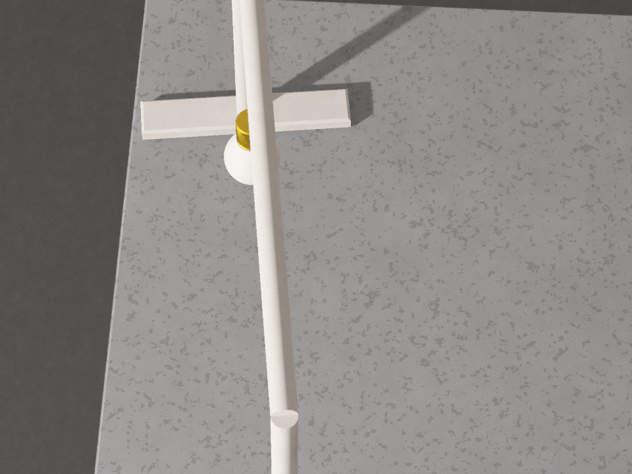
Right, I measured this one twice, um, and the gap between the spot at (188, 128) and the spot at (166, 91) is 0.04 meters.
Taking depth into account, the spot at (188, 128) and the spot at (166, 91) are 0.04 meters apart.
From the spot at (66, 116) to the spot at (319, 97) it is 0.99 meters.
